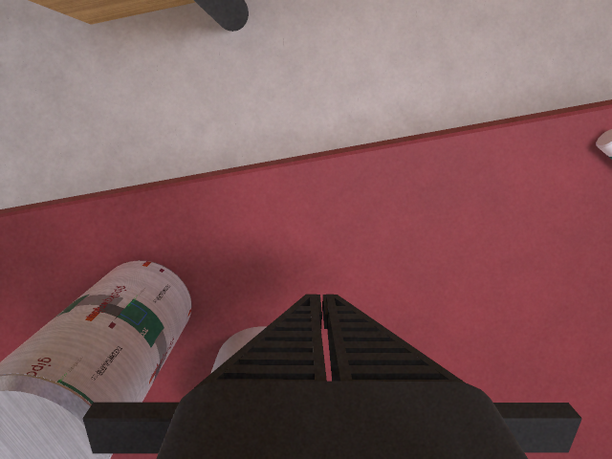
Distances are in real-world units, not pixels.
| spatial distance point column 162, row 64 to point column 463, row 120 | 87.2 centimetres |
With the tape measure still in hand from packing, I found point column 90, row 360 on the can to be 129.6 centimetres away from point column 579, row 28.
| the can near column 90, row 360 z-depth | 16.1 centimetres |
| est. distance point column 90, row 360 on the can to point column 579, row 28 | 129.6 centimetres |
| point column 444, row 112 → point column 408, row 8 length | 29.1 centimetres |
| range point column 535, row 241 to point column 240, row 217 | 20.6 centimetres |
